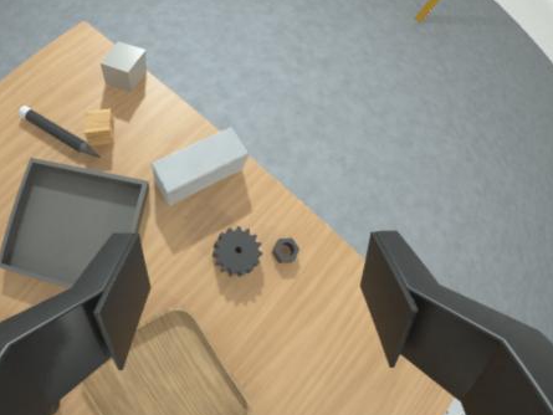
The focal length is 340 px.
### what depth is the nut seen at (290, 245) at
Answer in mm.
381 mm

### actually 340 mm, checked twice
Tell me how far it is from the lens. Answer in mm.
340 mm

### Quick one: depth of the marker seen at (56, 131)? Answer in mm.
302 mm

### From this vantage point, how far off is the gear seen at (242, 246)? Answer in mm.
312 mm

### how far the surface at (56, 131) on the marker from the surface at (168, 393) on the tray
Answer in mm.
290 mm

